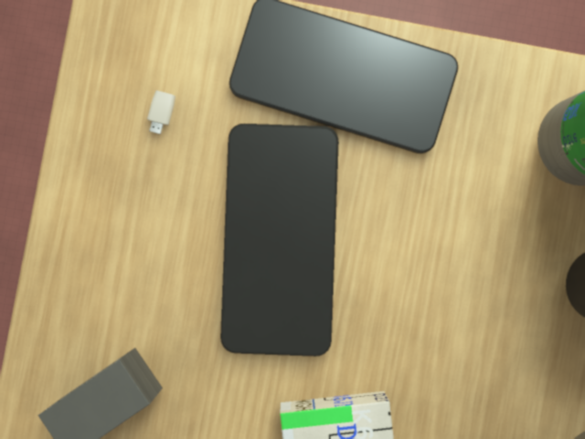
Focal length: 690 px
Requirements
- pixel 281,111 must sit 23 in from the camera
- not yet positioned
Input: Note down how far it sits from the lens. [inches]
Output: 18.1 in from the camera.
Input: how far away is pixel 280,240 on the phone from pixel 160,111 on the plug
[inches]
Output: ~4.6 in
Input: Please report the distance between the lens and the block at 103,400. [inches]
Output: 16.4 in from the camera.
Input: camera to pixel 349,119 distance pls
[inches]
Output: The depth is 17.8 in.
